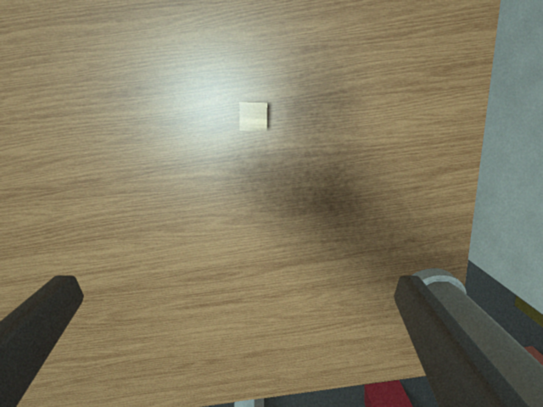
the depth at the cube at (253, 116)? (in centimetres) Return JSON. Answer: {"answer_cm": 28.5}
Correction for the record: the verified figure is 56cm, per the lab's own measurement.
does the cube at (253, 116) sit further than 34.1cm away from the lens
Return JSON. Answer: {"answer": true}
